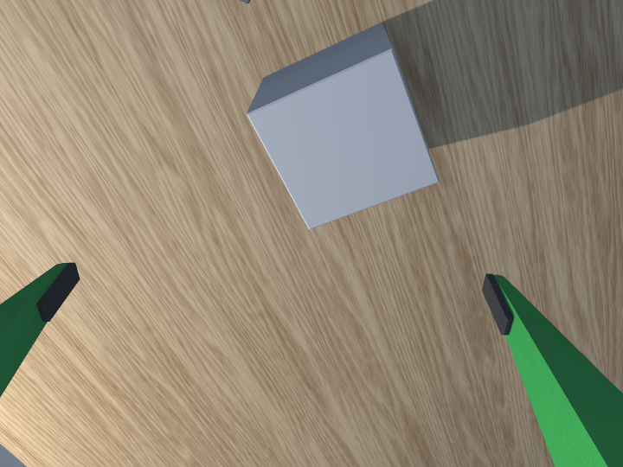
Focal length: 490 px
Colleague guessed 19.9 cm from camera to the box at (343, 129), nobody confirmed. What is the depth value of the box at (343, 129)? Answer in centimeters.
21.9
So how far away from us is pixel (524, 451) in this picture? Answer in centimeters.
43.7
